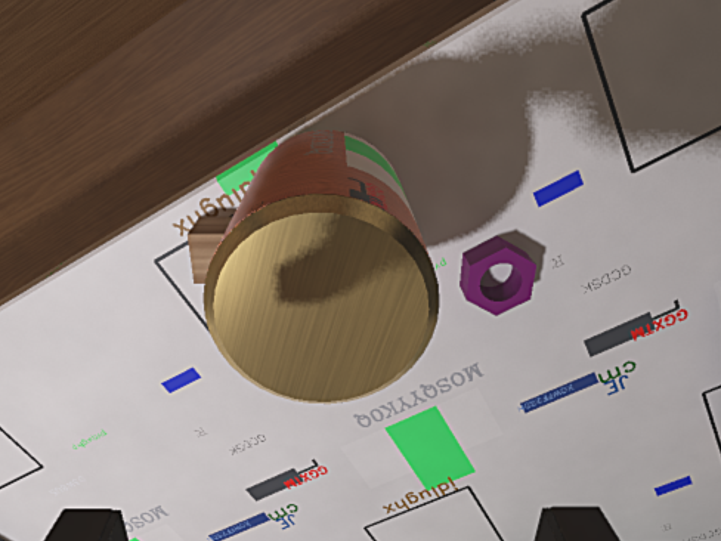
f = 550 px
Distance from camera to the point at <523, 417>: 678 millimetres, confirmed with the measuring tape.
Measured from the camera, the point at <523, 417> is 678 millimetres away.
